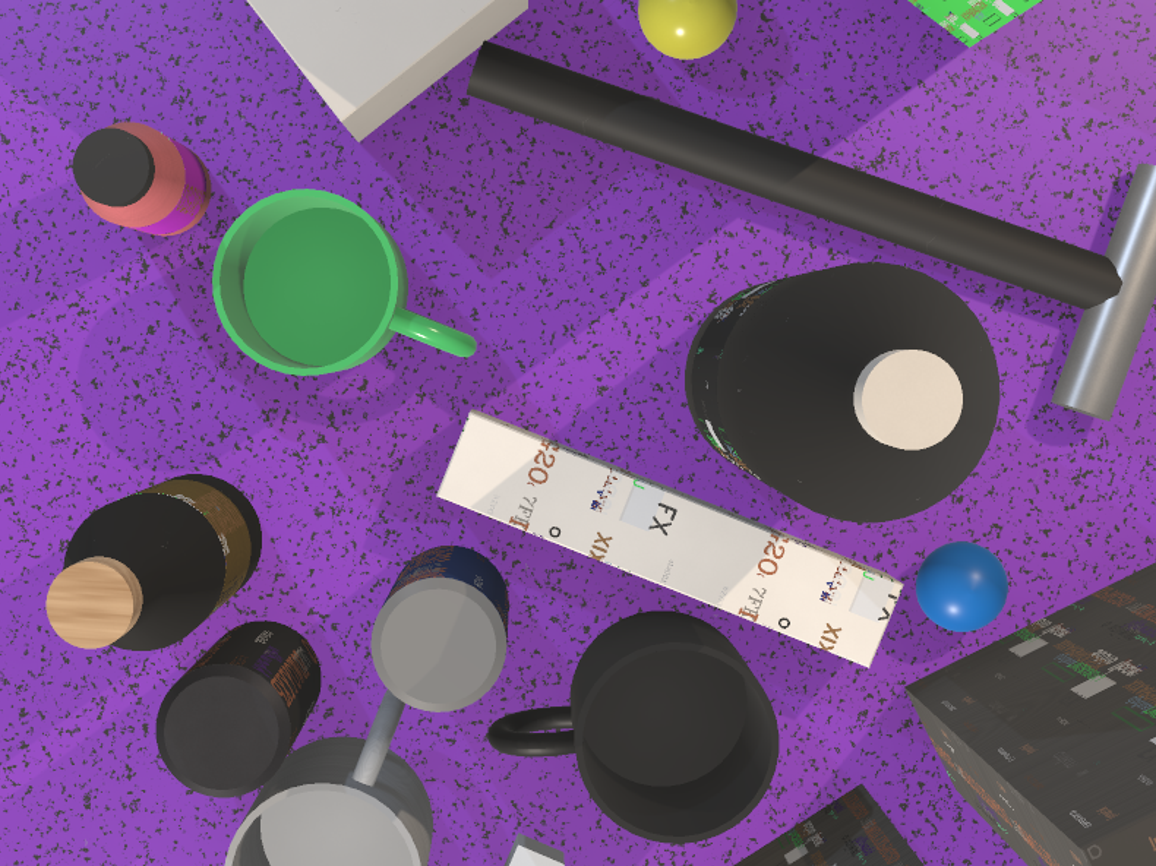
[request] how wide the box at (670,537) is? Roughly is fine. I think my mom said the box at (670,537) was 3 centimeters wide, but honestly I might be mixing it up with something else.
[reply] 4 centimeters
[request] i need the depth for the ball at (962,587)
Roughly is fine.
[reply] 89 centimeters
